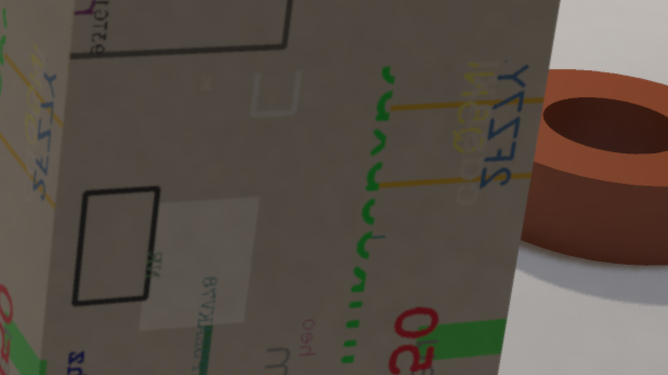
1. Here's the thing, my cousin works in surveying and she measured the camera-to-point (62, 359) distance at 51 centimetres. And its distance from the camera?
51 centimetres
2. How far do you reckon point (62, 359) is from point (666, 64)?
about 49.9 centimetres
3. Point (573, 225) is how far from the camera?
about 81.8 centimetres
